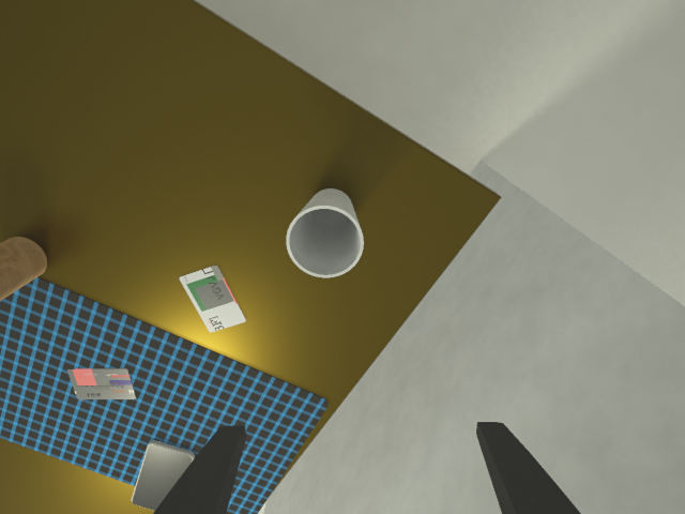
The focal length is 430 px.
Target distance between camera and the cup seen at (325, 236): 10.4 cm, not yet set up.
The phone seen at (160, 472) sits 65.8 cm from the camera.
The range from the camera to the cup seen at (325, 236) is 48.1 cm.
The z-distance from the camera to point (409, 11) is 104.9 cm.
